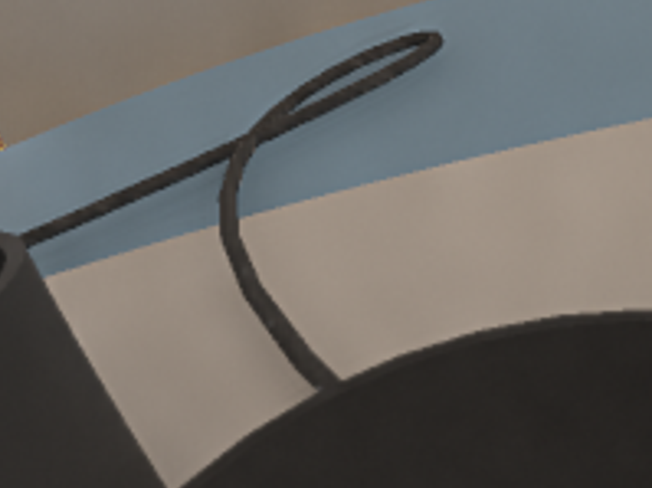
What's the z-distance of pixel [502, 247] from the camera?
Estimated at 26.2 cm.
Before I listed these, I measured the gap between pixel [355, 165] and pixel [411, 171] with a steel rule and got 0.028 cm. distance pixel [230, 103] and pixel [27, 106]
Straight line: 19.9 cm.
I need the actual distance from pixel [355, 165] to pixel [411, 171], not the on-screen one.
0.028 cm can't be right. It looks like about 2.5 cm.
